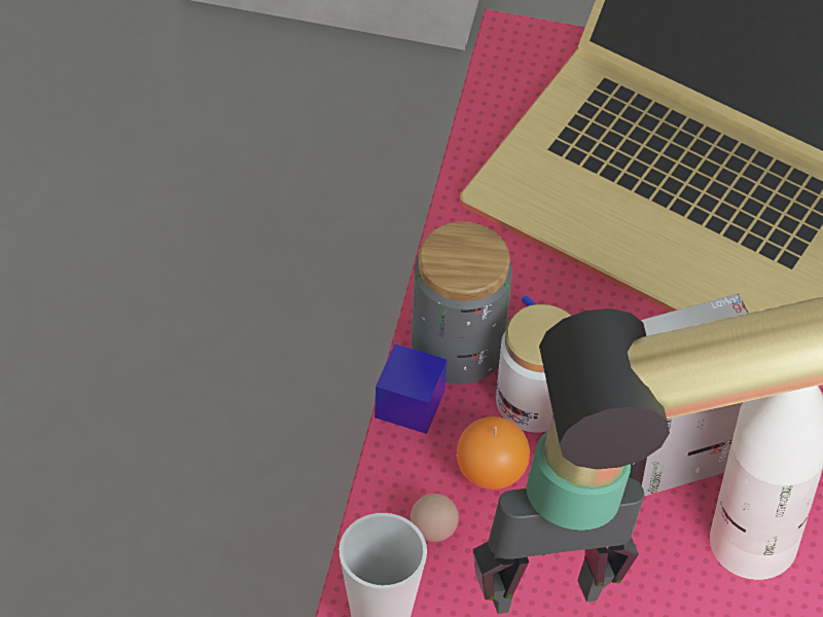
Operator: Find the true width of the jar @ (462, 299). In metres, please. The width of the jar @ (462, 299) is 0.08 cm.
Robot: That 0.08 cm doesn't fit this picture. I'd estimate 0.08 m.
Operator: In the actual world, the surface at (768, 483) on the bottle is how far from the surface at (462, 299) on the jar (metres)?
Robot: They're about 0.31 m apart.
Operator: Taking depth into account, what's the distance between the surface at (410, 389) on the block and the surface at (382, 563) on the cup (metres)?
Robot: About 0.17 m apart.
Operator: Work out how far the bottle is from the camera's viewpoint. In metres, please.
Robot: It's roughly 1.95 m from the lens.
